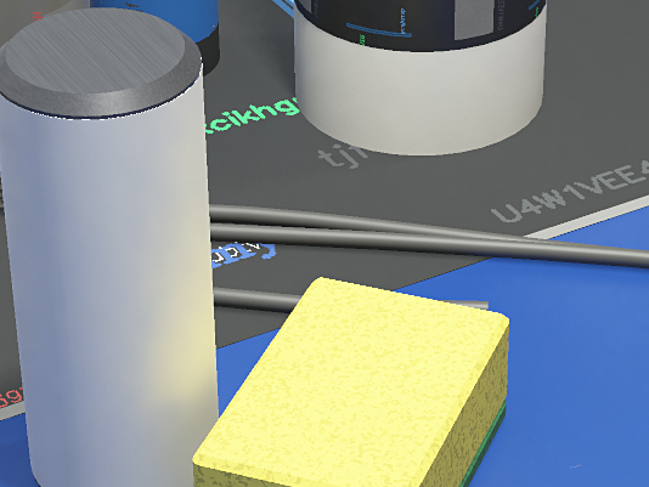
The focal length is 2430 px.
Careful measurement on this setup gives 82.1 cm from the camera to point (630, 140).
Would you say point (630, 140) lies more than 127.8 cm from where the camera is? no
